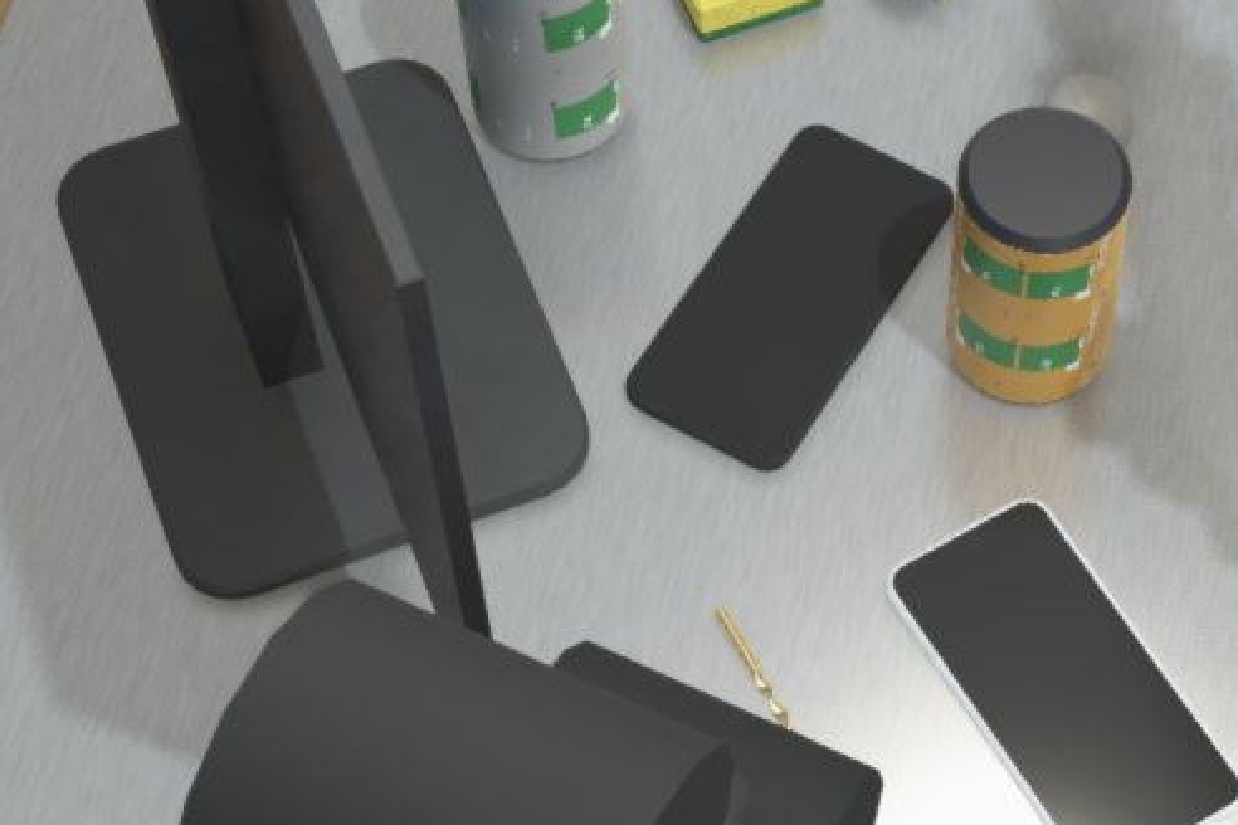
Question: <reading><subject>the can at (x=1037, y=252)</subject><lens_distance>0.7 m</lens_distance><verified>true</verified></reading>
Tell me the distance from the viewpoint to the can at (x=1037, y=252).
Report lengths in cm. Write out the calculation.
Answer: Distance ≈ 70.0 cm (your figure)
Answer: 70.0 cm
